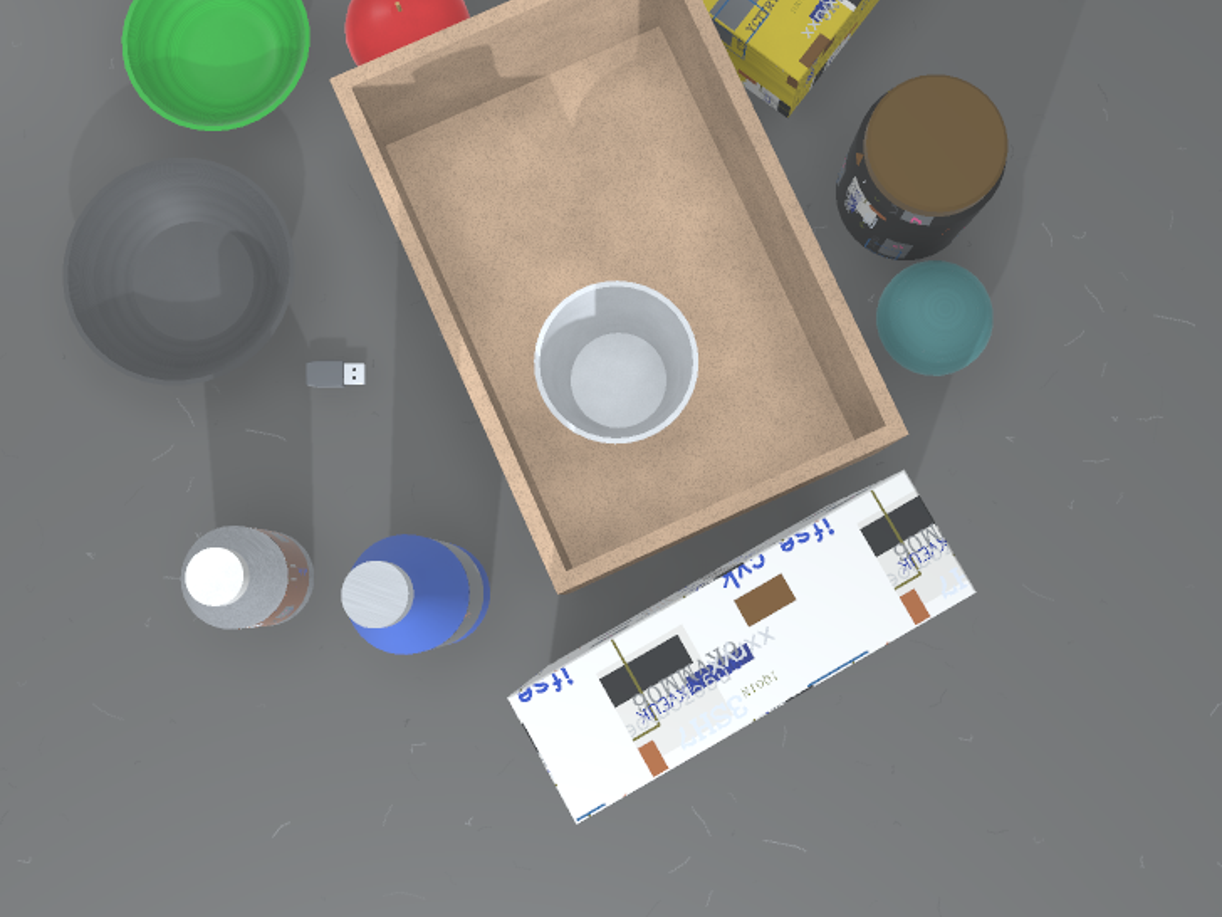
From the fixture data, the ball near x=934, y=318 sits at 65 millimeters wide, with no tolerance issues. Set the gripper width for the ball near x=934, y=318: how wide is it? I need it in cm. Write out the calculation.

Actual size = 6.5 cm (your figure)
No estimate is needed, so the answer is 6.5 cm.
